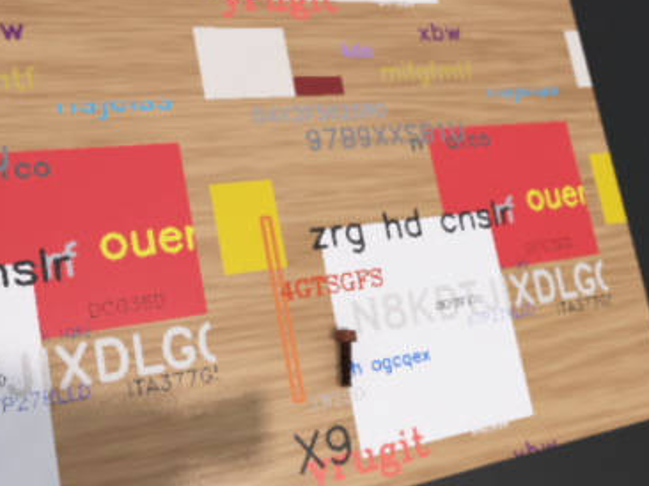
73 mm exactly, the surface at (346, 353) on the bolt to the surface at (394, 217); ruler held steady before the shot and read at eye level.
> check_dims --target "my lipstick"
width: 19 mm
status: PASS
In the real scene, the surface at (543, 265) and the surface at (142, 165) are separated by 208 mm, point to point.
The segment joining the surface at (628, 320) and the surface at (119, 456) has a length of 270 mm.
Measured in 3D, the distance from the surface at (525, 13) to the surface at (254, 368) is 254 mm.
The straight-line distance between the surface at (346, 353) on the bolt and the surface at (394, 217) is 73 mm.
